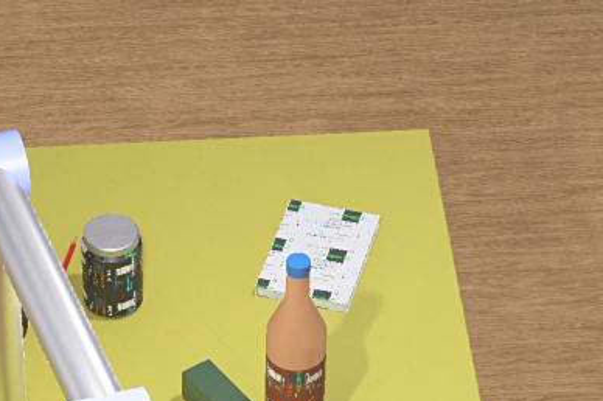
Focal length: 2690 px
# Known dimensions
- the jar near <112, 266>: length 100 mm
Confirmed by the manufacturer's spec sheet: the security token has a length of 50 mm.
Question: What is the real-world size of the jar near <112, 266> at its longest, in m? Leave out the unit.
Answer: 0.1

